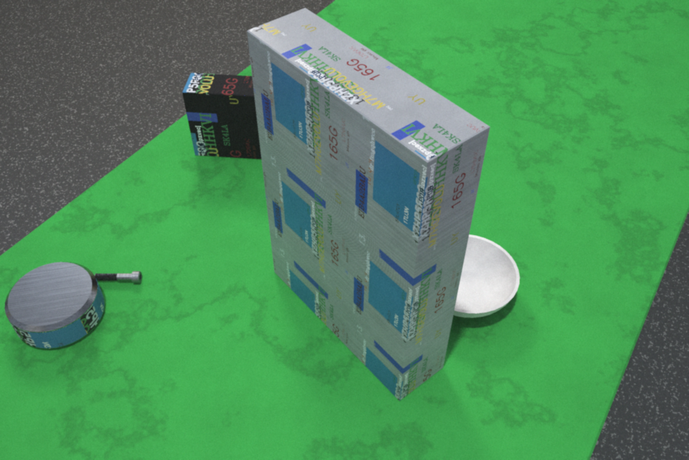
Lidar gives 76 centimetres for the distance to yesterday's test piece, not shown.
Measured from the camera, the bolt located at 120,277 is 69.1 centimetres away.
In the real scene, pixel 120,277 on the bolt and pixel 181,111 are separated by 155.1 centimetres, point to point.
